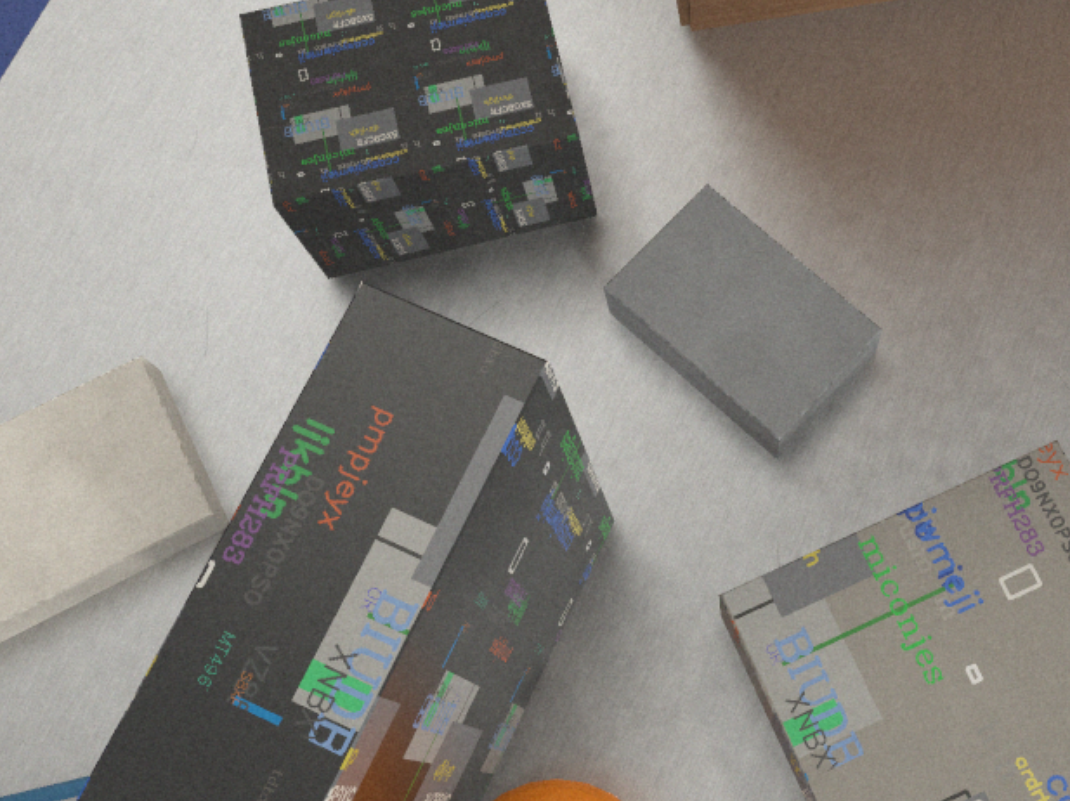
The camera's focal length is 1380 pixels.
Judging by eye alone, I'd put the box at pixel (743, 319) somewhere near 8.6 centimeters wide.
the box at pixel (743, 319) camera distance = 58.9 centimeters.
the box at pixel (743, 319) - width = 7.1 centimeters.
